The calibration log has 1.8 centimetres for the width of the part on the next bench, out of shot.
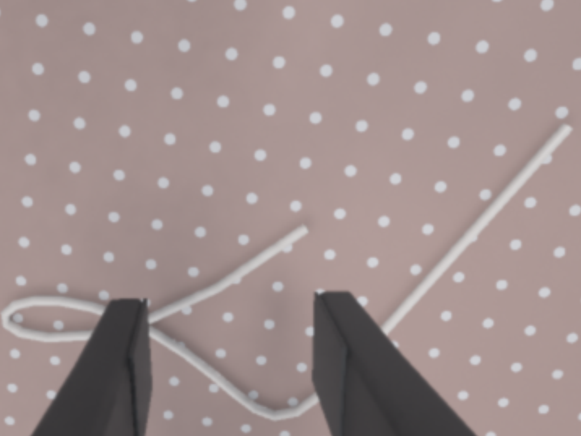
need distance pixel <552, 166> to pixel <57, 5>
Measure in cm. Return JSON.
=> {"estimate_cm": 17.9}
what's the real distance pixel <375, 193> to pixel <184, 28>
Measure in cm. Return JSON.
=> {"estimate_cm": 8.9}
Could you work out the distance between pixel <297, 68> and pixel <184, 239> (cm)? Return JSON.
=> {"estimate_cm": 7.3}
